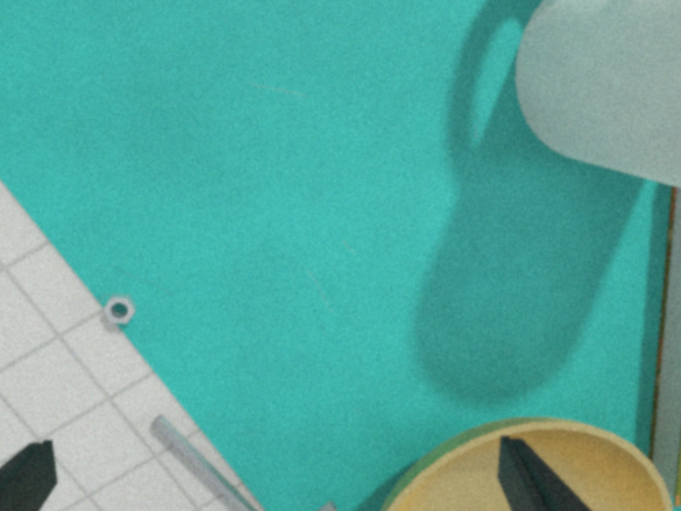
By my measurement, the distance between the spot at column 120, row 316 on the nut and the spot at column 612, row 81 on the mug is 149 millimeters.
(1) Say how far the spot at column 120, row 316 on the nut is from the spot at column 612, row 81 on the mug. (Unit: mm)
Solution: 149 millimeters
